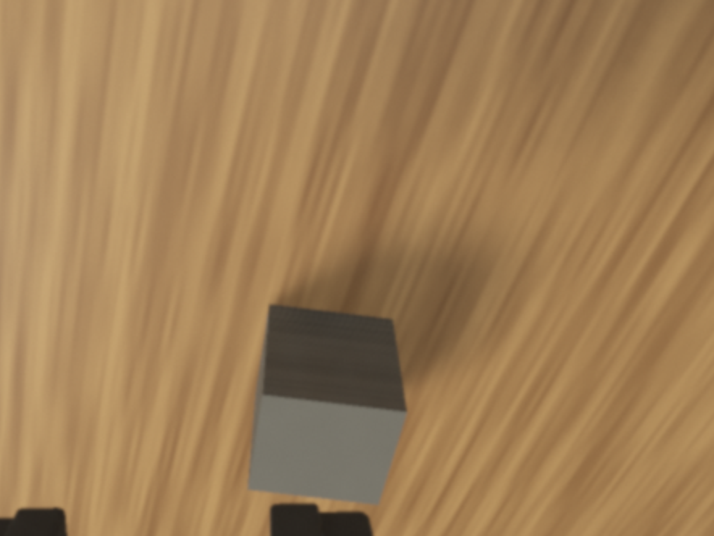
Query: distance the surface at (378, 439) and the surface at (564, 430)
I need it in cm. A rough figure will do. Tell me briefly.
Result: Close to 6 centimeters.
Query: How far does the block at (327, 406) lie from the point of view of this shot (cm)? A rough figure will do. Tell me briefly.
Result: Looks like 13 centimeters.
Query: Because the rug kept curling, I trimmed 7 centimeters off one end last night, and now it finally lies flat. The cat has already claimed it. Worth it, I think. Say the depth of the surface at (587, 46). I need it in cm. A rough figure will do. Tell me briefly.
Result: The camera is 12 centimeters from the surface at (587, 46).
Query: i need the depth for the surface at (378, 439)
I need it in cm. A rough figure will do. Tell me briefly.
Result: Close to 14 centimeters.
